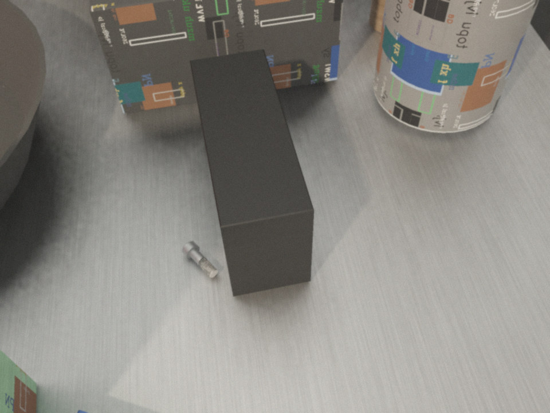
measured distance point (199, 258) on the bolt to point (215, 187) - 2 inches
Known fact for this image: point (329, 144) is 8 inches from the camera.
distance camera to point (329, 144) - 8 inches
